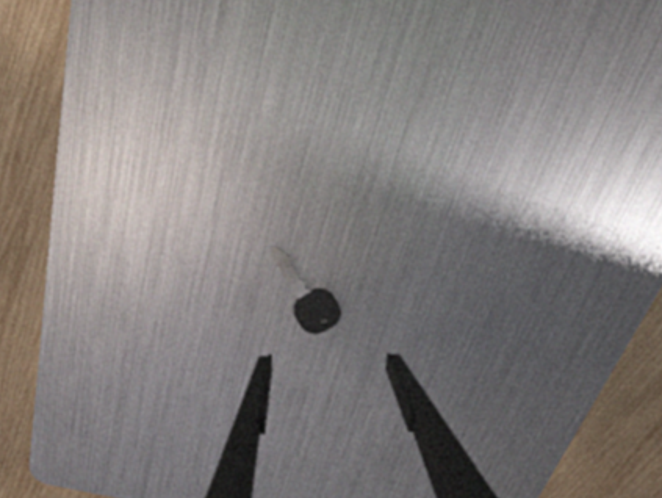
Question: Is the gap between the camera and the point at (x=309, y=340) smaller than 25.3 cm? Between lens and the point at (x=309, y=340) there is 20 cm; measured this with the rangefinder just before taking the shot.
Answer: yes

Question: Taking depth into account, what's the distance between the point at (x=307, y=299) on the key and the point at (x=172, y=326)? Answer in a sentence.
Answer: I get 8.2 cm.

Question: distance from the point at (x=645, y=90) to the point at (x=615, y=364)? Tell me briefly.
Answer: Straight line: 16 cm.

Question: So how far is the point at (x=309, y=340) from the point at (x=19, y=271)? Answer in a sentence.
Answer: It comes to 17 cm.

